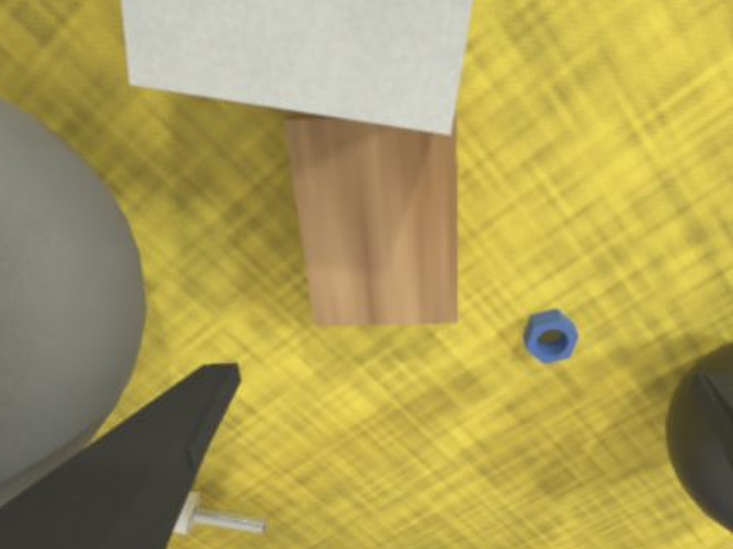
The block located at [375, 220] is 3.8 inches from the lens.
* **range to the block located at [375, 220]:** 3.8 inches
